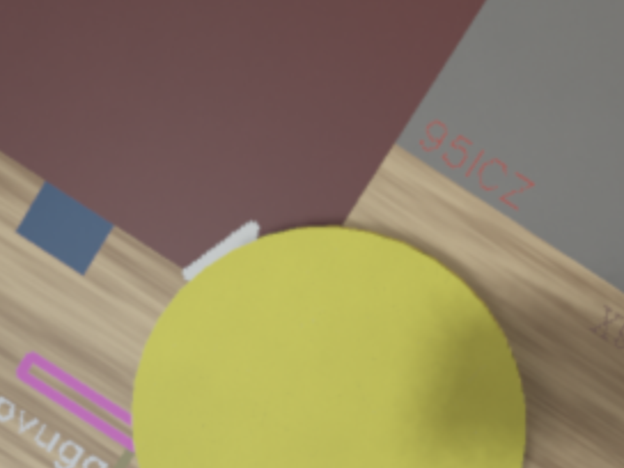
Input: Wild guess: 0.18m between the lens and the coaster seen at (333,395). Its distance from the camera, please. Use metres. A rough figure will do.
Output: about 0.2m
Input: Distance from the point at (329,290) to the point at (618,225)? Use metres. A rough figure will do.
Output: about 0.07m
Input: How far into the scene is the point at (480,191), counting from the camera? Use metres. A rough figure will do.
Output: about 0.19m
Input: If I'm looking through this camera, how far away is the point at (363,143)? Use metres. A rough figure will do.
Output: about 0.2m
